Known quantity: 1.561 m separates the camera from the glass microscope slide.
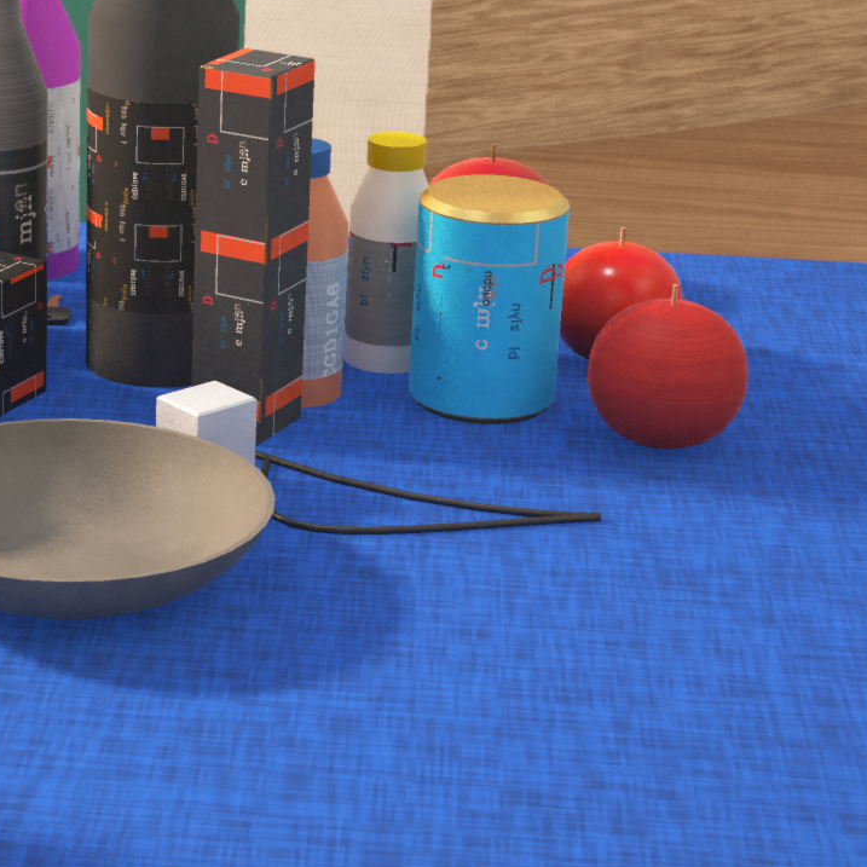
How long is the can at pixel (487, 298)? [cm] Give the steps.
Distance ≈ 130.7 cm
Opposite edges: (481, 424), (495, 176)
Apparent size = √((495 − 481)² + (424 − 176)²) = 248 px
Focal length ≈ 2620 px
Physical size = distance × apparent size ÷ focal length = 130.7 × 248 ÷ 2620 = 12.4 cm
